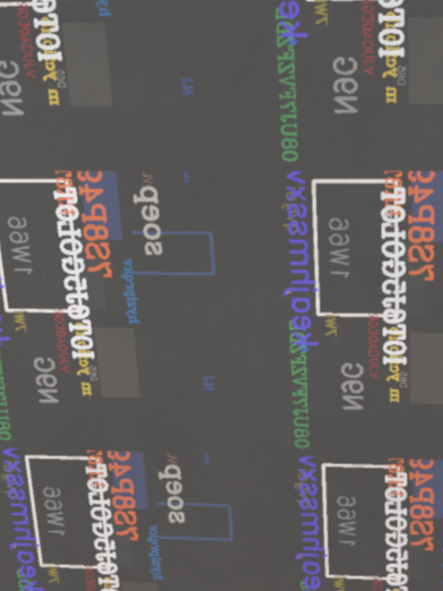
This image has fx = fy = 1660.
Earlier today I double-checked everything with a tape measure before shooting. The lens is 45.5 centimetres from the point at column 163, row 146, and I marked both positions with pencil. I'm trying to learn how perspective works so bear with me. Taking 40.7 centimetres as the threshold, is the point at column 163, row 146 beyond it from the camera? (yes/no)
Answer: Yes
